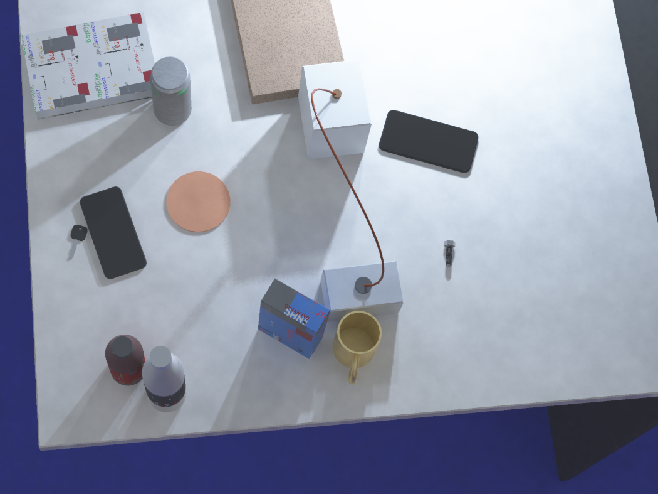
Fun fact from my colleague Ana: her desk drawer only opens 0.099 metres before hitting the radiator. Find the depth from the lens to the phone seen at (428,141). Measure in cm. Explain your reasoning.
Actual span ≈ 7.1 cm
Edges: (423, 161), (434, 120)
Apparent span = √((434 − 423)² + (161 − 120)²) = 42 px
Focal length ≈ 1350 px
Depth = focal length × actual span ÷ apparent span = 1350 × 7.1 ÷ 42 = 228.2 cm
